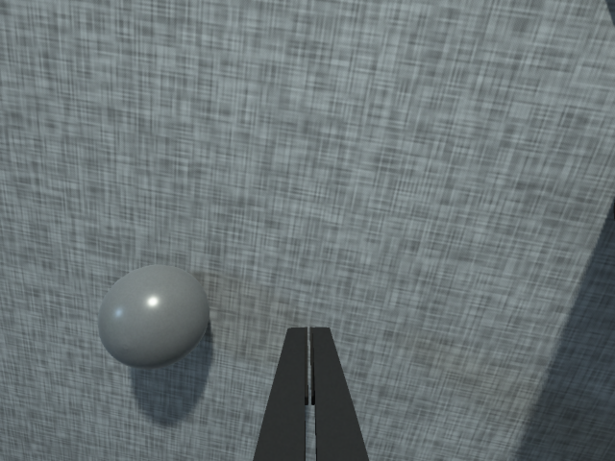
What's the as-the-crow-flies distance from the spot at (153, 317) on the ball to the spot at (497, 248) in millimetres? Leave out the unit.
139
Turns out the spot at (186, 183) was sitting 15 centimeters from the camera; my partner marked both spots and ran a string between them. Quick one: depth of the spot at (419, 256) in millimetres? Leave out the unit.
148
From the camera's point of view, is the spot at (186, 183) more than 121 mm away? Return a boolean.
True
